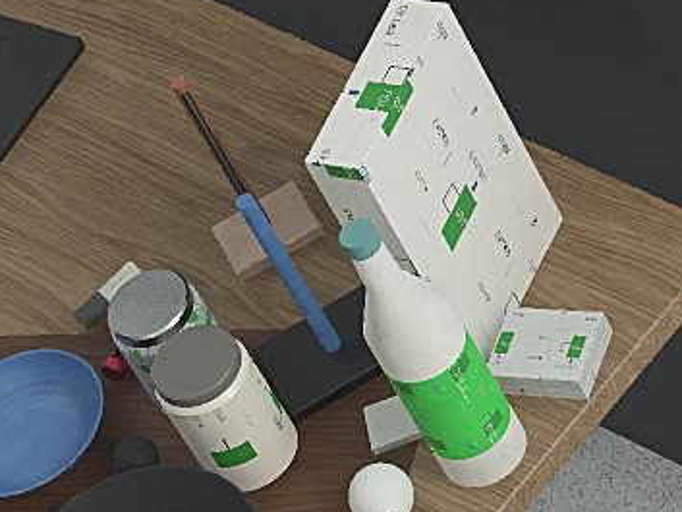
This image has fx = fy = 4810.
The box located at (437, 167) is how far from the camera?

~4 m

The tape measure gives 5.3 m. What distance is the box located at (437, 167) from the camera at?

5.3 m

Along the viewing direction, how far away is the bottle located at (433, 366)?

~5.19 m

